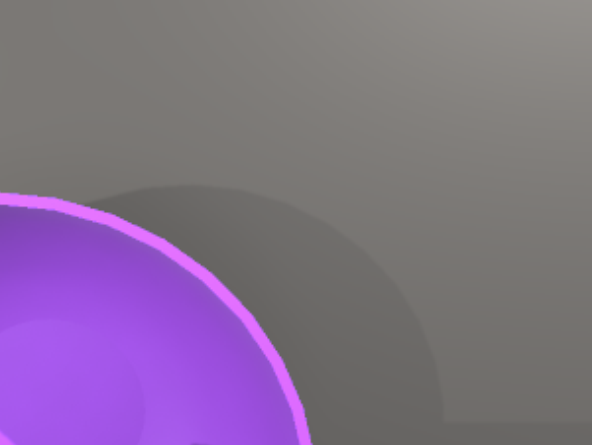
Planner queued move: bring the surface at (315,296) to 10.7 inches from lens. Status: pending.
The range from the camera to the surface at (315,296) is 8.5 inches.
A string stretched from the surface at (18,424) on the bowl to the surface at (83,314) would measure 2 inches.
